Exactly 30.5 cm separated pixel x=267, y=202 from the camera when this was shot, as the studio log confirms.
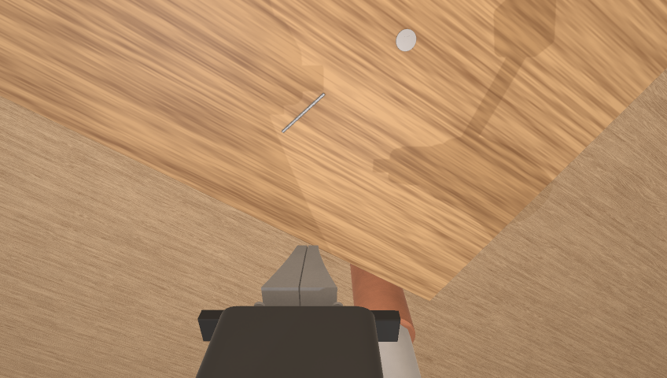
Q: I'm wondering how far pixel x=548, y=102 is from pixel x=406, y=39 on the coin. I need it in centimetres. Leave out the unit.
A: 13.6
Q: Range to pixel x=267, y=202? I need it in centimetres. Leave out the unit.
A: 30.5
